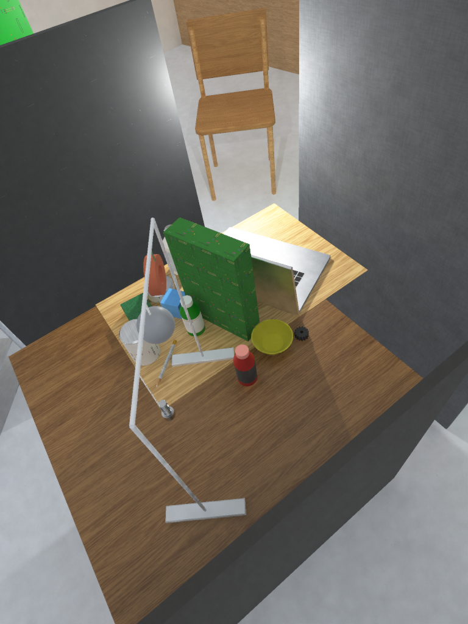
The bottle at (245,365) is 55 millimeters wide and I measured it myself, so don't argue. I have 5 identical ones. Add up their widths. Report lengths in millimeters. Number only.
275
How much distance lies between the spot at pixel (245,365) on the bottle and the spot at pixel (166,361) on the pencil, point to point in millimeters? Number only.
281
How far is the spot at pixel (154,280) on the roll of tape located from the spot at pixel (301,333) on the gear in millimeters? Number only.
574
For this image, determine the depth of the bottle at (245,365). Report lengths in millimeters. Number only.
1033
